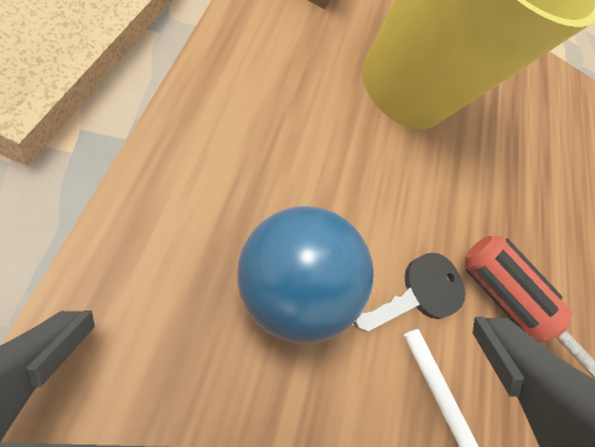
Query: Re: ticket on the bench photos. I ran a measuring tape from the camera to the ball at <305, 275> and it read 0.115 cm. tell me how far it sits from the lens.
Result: It looks closer to 0.115 meters, so I'd double-check that 0.115 cm.
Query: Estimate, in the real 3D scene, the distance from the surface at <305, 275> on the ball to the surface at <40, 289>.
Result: About 0.079 meters
